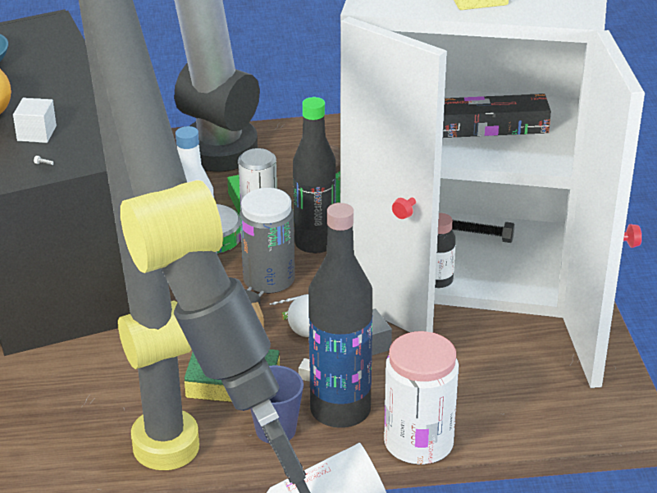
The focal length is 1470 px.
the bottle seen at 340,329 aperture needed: 0.07 metres.
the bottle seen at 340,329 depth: 1.72 metres.
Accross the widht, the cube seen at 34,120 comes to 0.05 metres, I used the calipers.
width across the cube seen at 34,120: 0.05 metres.
